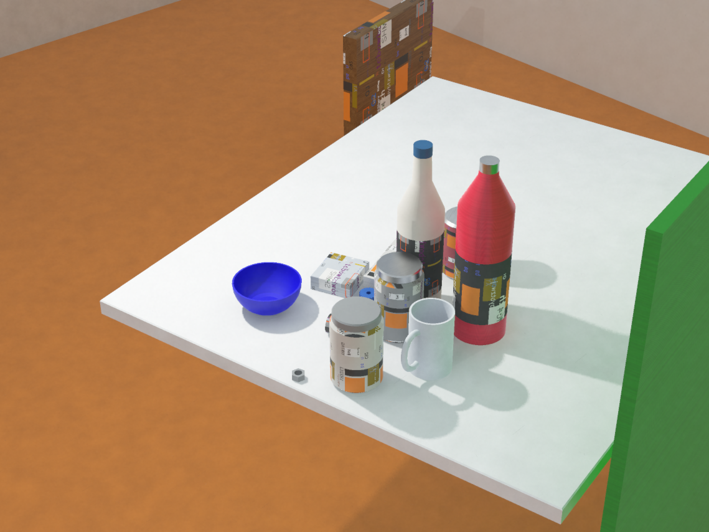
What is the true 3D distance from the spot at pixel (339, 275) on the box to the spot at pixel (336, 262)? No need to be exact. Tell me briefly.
Somewhere around 4 centimeters.

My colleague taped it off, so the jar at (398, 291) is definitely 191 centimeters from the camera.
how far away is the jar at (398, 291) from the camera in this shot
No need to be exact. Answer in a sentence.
No need to estimate: it's 191 centimeters.

